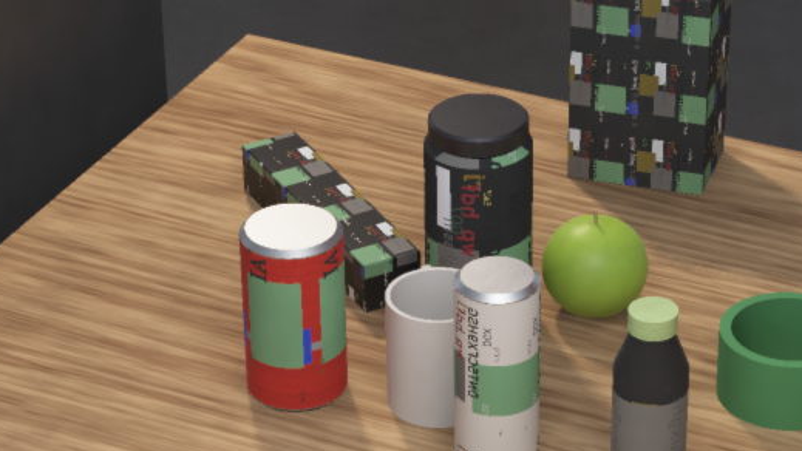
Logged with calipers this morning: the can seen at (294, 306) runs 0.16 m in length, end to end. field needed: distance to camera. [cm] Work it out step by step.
Physical size = 16.0 cm, as given
Edges: (290, 204), (296, 411)
Apparent size = √((296 - 290)² + (411 - 204)²) = 207 px
Focal length ≈ 3010 px
Depth = focal length · physical size / apparent size = 3010 · 16.0 / 207 = 232.7 cm
